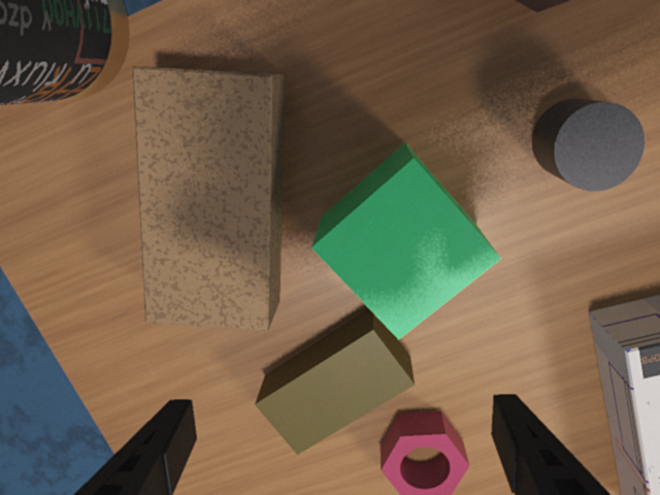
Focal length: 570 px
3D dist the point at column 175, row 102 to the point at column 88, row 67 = 3.1cm.
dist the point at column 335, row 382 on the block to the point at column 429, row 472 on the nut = 6.9cm.
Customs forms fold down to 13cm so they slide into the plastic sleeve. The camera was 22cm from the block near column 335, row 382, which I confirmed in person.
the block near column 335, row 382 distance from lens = 22cm.
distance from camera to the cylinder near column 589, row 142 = 18.4cm.
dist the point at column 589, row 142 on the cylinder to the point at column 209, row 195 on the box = 12.8cm.
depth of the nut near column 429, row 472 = 24.8cm.
